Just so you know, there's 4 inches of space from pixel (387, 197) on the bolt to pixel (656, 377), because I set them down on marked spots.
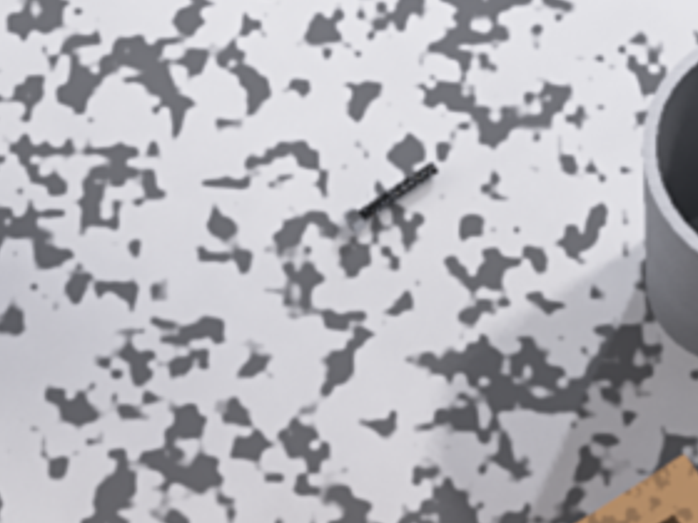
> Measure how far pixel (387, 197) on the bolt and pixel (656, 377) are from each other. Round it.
4 inches
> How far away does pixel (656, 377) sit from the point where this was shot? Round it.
28 inches
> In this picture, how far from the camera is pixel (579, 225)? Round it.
29 inches
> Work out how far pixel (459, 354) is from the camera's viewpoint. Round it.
28 inches
